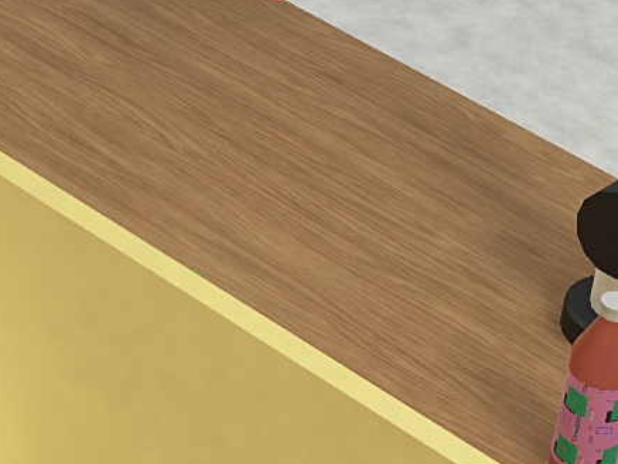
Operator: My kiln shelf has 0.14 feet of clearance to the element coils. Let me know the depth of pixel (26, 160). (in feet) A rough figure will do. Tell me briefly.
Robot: Somewhere near 9 feet.
